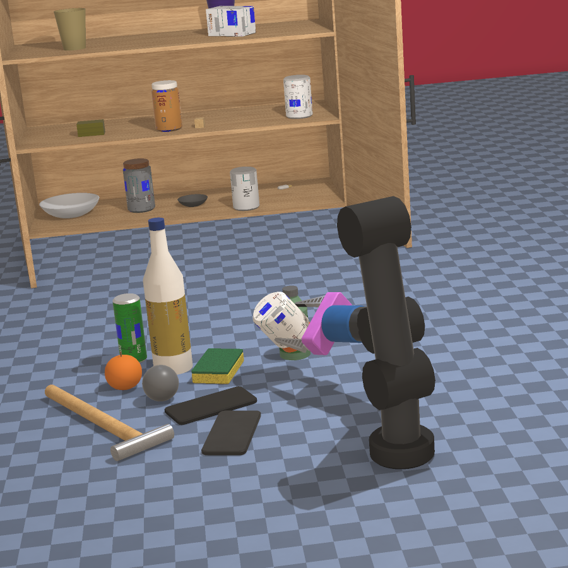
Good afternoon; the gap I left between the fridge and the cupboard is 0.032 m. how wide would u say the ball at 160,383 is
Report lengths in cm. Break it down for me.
Distance ≈ 219.7 cm
Endpoints: (142, 383), (178, 383)
Apparent size = 178 − 142 = 36 px
Focal length ≈ 1210 px
True size = distance × apparent size / focal length = 219.7 × 36 / 1210 = 6.5 cm
